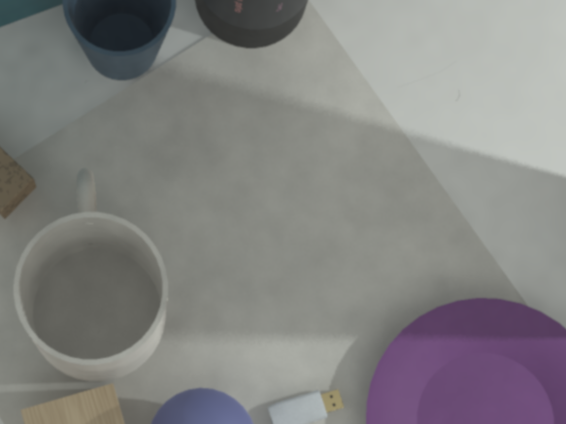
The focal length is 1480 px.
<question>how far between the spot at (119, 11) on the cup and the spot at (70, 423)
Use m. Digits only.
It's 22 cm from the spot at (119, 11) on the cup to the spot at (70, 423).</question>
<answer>0.22</answer>
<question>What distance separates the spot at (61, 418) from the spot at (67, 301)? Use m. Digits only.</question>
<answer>0.065</answer>
